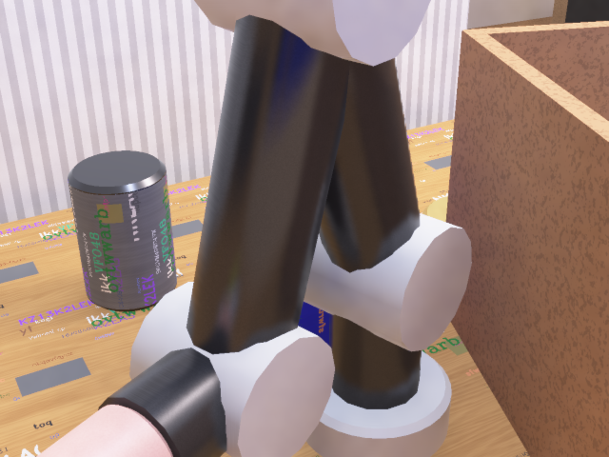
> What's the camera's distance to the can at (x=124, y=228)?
61.3 centimetres
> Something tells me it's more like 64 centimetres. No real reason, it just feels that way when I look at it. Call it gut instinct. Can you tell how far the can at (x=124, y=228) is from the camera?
61.3 centimetres
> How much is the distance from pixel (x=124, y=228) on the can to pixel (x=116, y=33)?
26.7 centimetres
